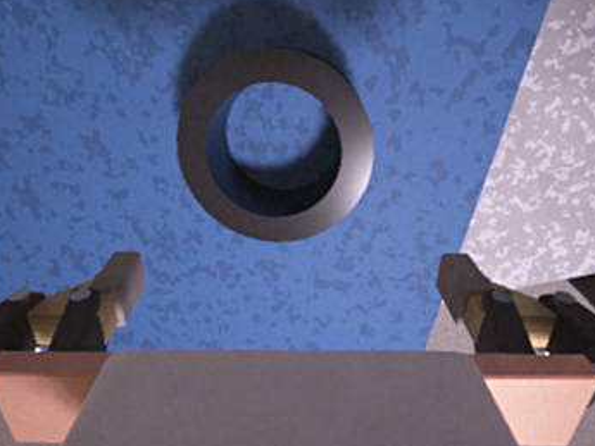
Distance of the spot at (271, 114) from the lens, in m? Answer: Approx. 0.254 meters
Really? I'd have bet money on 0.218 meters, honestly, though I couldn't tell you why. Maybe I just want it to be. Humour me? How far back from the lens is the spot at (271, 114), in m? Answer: Approx. 0.254 meters
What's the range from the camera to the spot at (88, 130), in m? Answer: Approx. 0.269 meters
